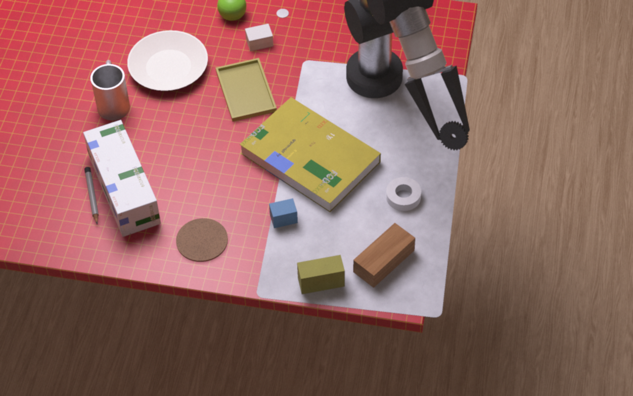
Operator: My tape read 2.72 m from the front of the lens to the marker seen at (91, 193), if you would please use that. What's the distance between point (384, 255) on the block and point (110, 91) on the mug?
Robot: 0.63 m.
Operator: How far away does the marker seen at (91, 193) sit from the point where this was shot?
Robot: 2.72 m.
